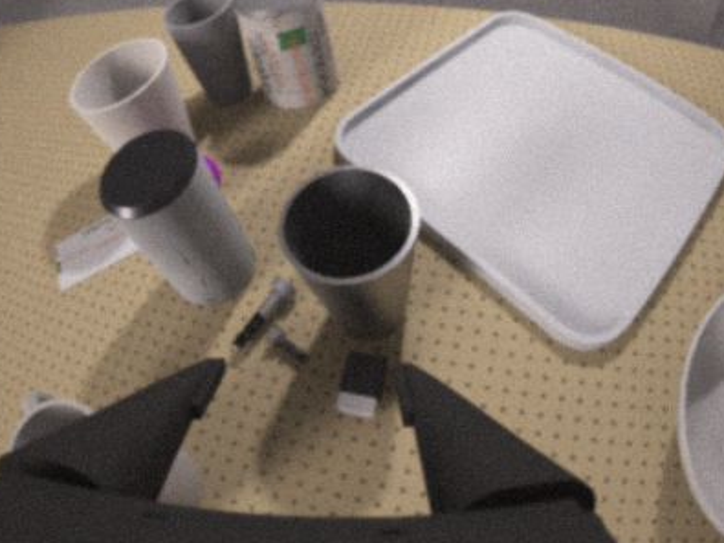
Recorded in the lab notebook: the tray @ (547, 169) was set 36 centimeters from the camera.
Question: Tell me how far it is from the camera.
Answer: 36 centimeters

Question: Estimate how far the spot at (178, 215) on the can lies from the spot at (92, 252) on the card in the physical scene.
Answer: around 17.9 centimeters

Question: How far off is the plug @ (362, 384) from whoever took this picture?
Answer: around 28.8 centimeters

